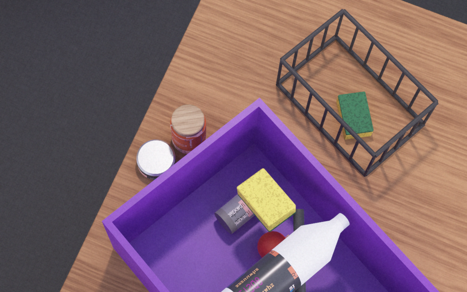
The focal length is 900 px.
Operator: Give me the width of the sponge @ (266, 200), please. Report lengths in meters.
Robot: about 0.07 m
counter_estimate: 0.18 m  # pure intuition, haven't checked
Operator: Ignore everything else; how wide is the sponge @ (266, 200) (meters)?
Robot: about 0.07 m
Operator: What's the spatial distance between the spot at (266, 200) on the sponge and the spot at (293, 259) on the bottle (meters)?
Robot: about 0.14 m
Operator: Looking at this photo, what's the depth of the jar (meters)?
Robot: about 1.89 m
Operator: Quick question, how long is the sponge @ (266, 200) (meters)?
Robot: about 0.11 m
